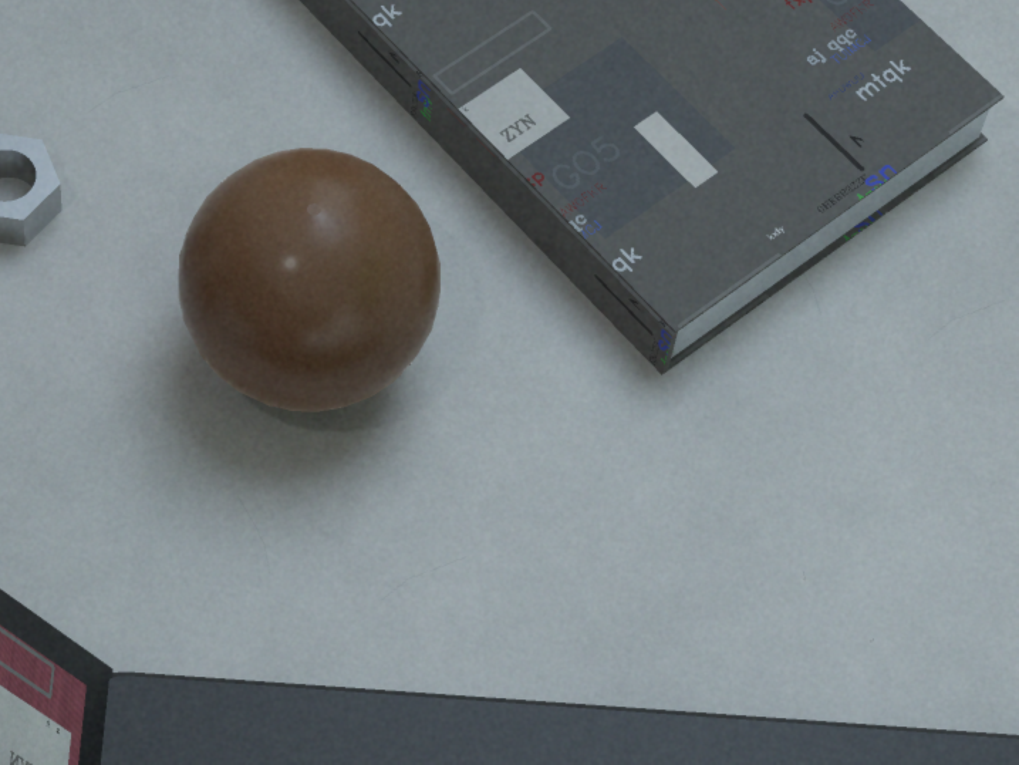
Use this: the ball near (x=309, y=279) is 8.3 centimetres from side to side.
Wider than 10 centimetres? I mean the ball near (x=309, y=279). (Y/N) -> N.
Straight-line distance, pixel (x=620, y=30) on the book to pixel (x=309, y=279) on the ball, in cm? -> 18
